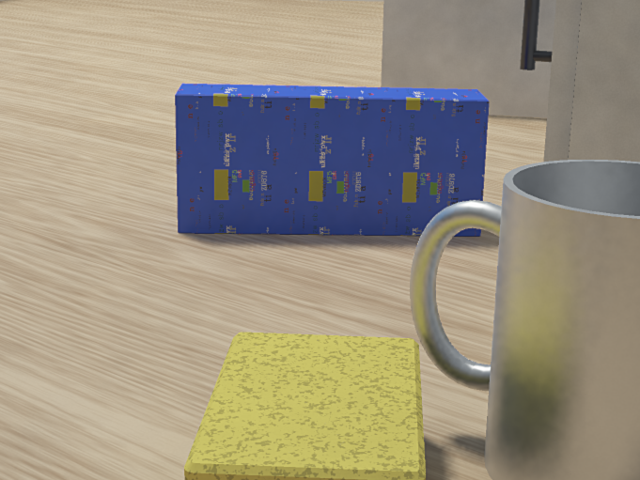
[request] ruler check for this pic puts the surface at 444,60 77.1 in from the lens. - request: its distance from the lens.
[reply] 77.1 in
